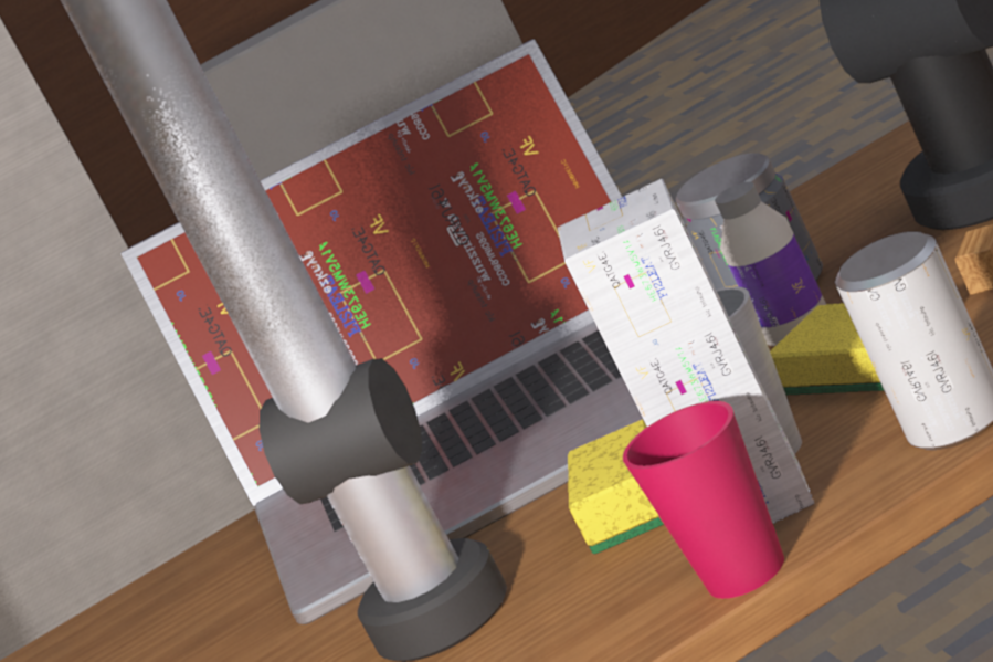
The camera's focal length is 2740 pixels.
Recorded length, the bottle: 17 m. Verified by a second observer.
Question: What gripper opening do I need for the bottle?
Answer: Around 0.05 m

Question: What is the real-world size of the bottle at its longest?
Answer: Roughly 0.11 m. The 17 m figure must have the wrong number or unit.

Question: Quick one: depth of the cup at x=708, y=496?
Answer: Around 1.59 m

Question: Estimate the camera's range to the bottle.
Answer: Around 1.91 m

